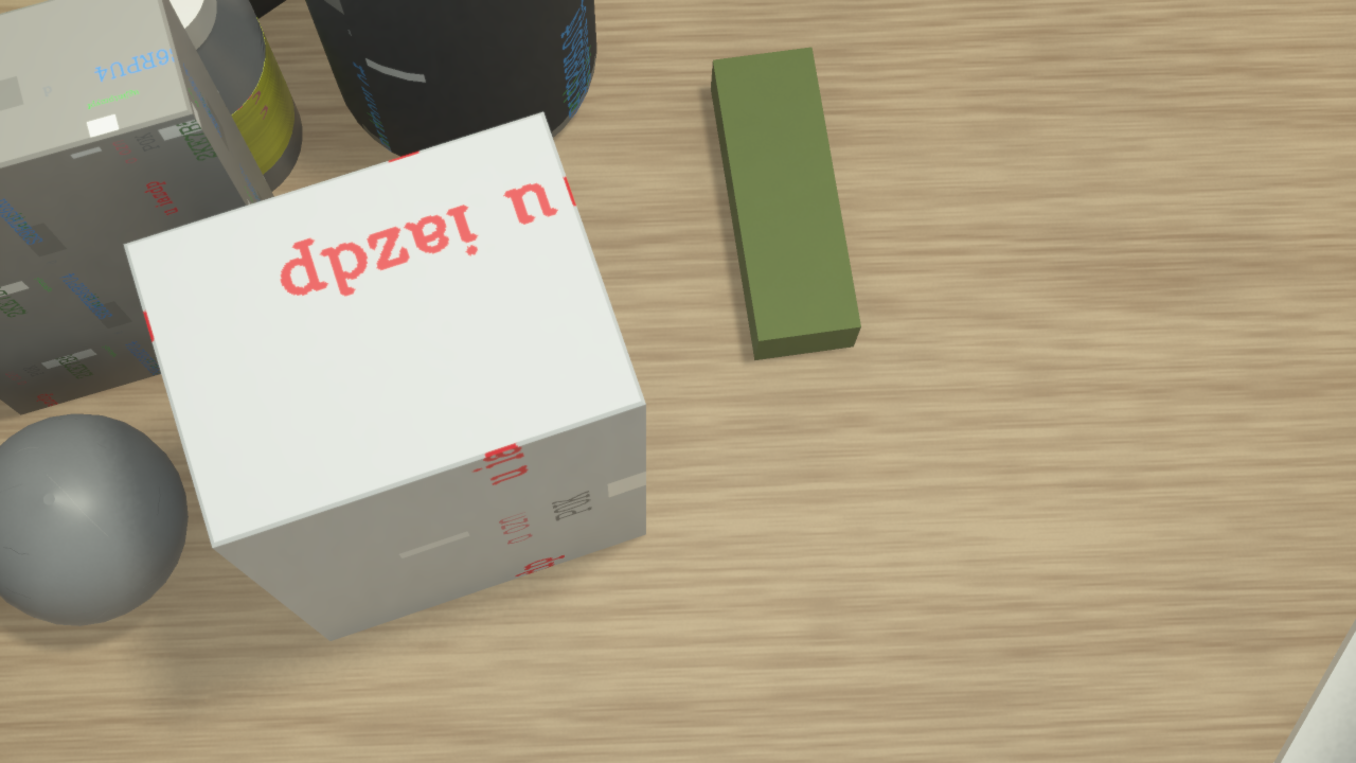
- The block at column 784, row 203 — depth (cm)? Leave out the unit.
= 57.2
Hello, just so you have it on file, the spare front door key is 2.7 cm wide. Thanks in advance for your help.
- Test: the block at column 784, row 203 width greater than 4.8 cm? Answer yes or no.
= no
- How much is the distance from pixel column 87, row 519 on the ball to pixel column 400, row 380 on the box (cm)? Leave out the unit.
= 13.9
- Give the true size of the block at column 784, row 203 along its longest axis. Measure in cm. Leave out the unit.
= 8.8
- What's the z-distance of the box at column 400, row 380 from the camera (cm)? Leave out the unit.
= 41.6
